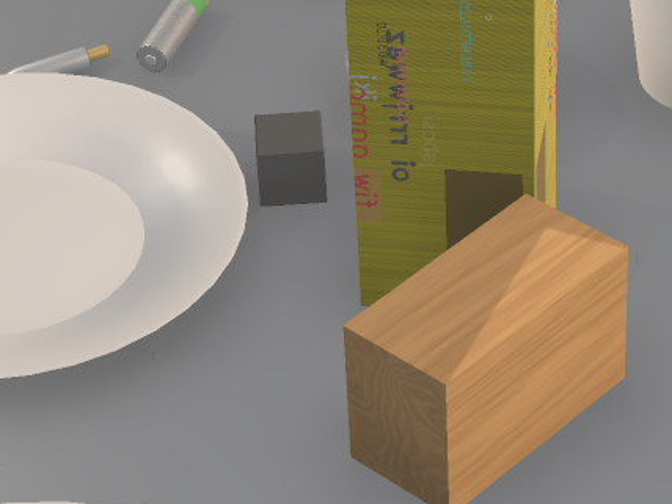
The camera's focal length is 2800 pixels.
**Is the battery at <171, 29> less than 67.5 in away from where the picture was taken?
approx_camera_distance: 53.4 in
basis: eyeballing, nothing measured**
yes

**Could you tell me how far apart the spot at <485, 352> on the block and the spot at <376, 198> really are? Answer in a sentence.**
The distance from the spot at <485, 352> on the block to the spot at <376, 198> is 4.2 in.

